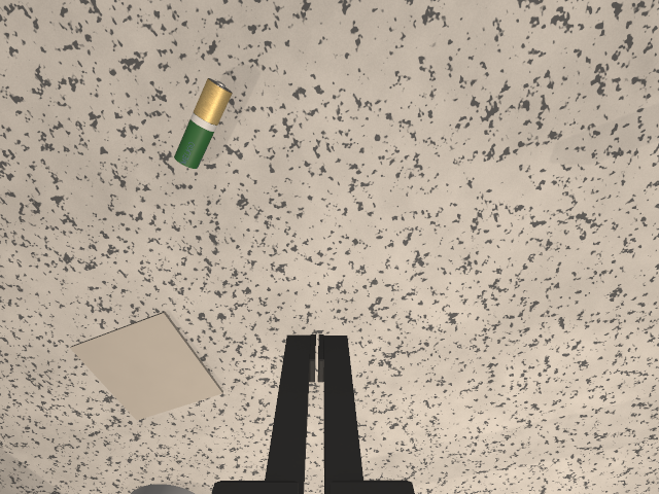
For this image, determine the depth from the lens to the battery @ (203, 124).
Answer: 17.7 cm
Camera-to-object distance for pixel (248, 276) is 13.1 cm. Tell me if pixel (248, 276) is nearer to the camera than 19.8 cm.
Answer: yes
